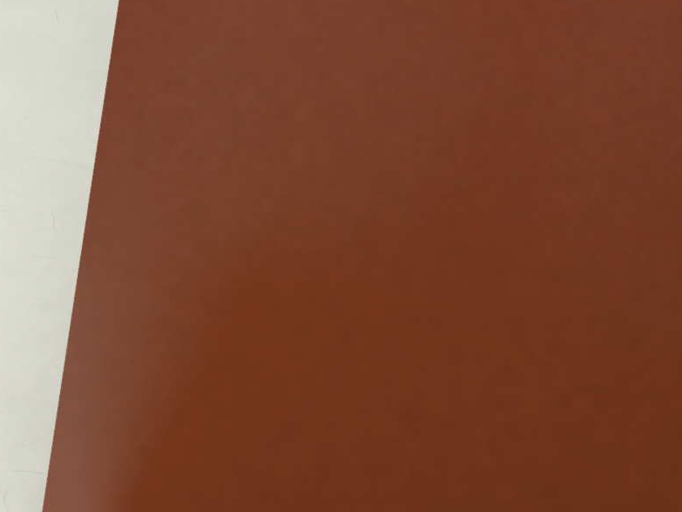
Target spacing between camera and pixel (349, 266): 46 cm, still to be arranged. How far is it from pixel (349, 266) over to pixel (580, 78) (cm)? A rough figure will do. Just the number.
7
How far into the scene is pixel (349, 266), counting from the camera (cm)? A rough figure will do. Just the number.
39
